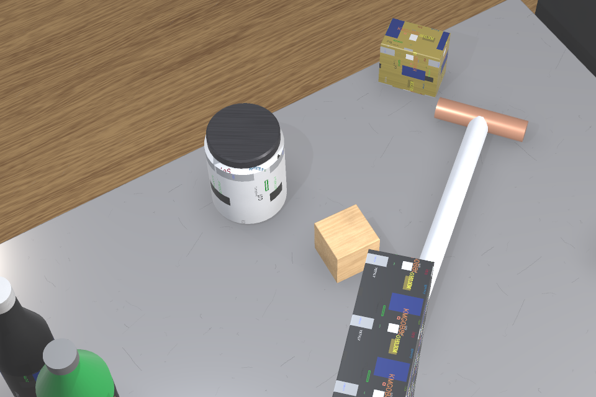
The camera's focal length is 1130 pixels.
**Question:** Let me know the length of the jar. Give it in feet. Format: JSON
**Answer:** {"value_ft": 0.5}

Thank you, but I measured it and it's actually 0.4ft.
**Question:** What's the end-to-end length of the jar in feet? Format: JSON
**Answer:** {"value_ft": 0.4}

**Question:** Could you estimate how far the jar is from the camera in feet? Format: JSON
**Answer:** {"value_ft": 3.4}

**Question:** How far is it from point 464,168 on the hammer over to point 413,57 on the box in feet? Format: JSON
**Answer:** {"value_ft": 0.4}

